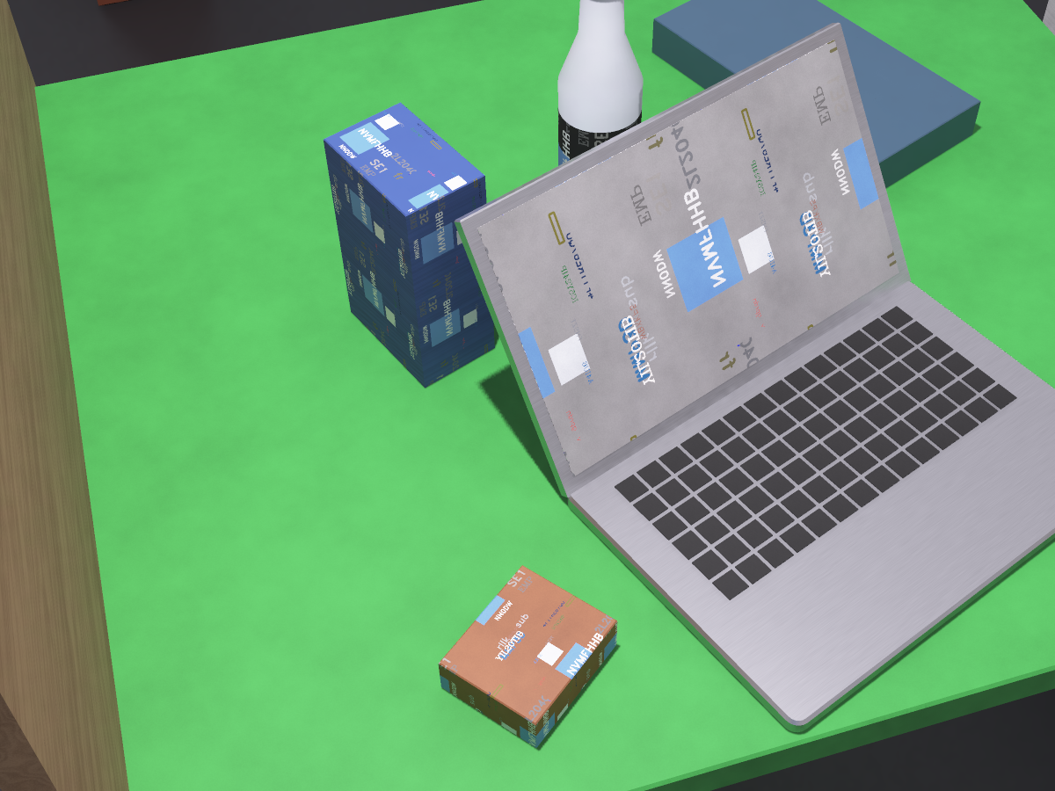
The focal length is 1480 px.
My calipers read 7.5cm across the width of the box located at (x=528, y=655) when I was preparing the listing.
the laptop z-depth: 104.2cm
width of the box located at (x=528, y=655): 7.5cm
